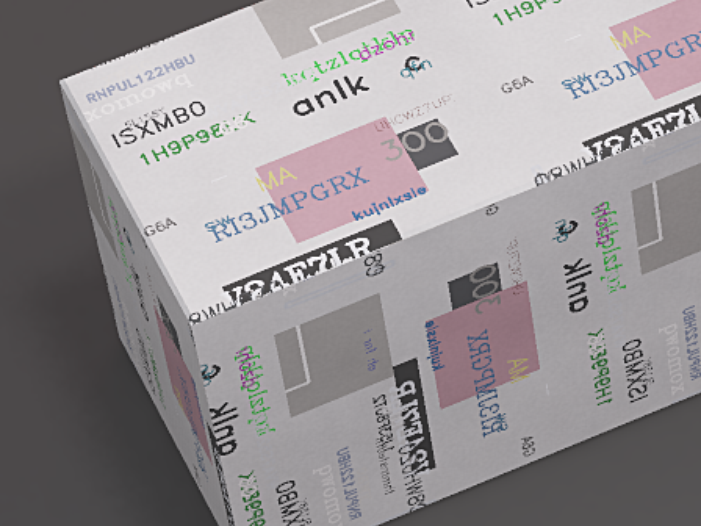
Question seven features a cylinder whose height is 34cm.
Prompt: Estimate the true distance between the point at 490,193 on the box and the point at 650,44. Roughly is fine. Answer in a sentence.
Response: Going straight from the point at 490,193 on the box to the point at 650,44 covers 4cm.

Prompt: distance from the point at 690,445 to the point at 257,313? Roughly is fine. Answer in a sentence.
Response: The straight-line distance between the point at 690,445 and the point at 257,313 is 10cm.

